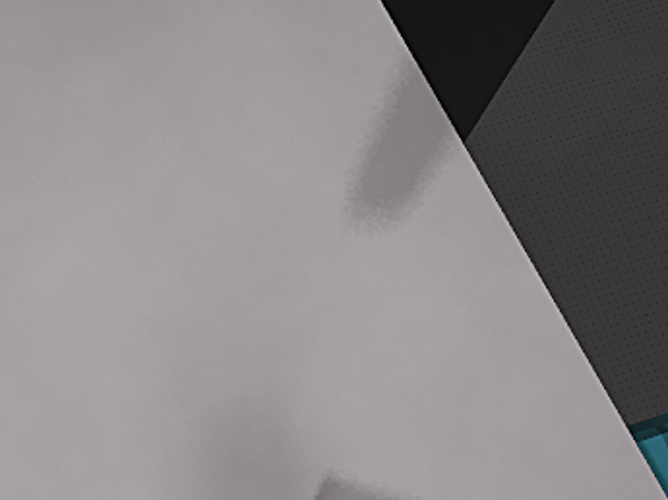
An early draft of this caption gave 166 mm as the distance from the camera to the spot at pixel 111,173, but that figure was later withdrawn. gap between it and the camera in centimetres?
20.9 cm
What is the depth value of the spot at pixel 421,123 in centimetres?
22 cm
